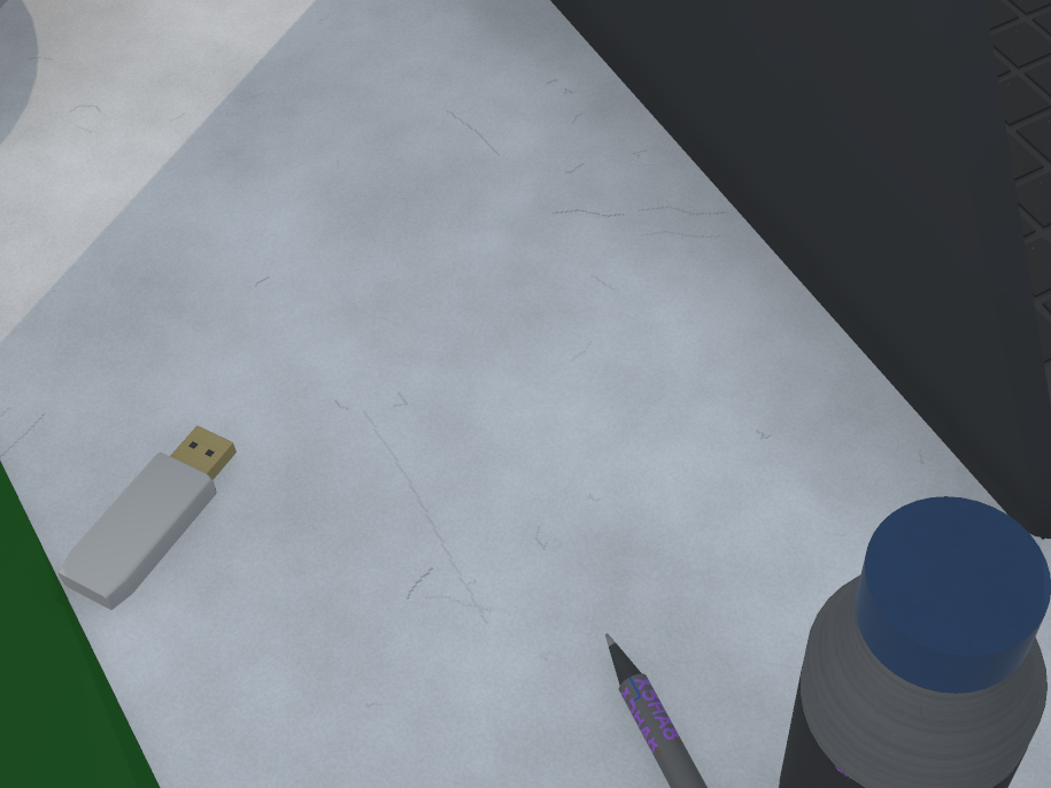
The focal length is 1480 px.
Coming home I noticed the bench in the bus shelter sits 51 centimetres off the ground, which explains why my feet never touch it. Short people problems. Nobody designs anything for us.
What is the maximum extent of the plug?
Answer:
The longest visible dimension of the plug is 5.3 centimetres.
